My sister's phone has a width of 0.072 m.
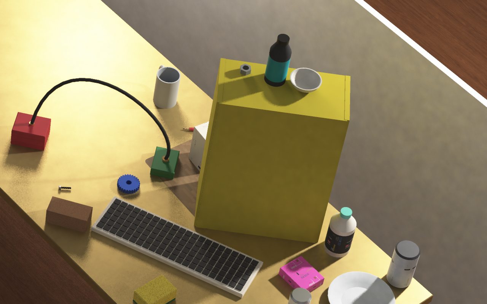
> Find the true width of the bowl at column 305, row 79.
0.08 m.
